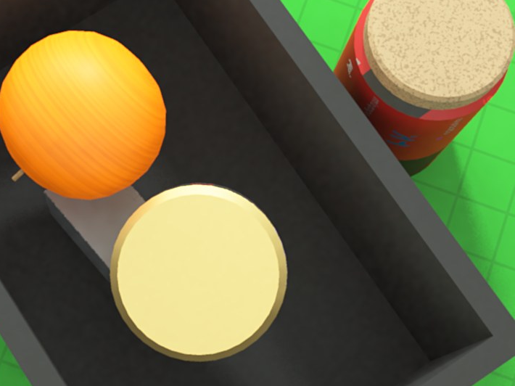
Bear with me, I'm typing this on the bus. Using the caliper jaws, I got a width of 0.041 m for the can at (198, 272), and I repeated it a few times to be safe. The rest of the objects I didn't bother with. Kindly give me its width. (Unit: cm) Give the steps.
Physical size = 4.1 cm (your figure)
No estimate is needed, so the answer is 4.1 cm.
